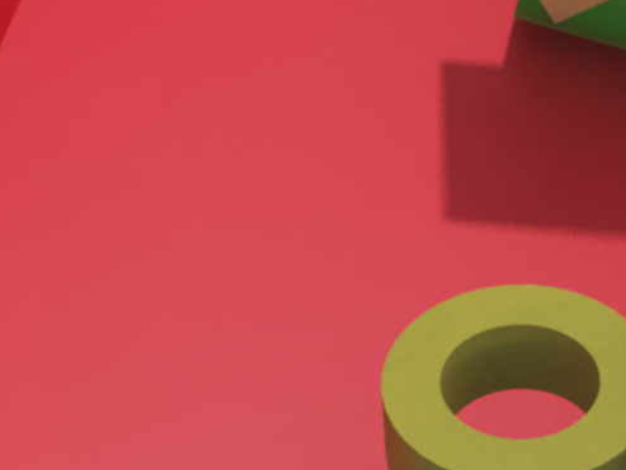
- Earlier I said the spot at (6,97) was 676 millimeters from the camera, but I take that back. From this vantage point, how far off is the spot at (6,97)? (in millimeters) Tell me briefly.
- Its depth is about 650 millimeters.
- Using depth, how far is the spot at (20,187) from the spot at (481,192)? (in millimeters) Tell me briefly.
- ~109 millimeters
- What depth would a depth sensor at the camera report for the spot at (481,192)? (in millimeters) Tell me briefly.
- It's roughly 651 millimeters from the lens.
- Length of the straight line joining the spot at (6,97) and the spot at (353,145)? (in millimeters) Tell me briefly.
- Roughly 83 millimeters.
